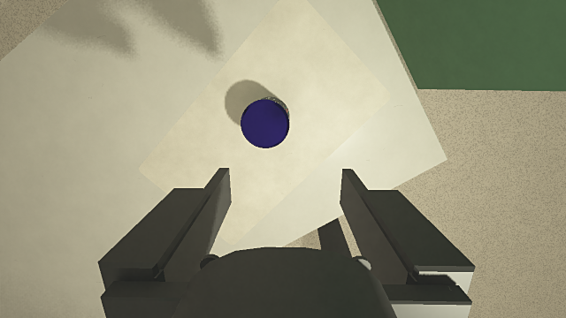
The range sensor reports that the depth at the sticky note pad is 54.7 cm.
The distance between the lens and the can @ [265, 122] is 36.6 cm.
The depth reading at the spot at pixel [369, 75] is 44.8 cm.
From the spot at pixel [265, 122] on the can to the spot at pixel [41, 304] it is 75.9 cm.
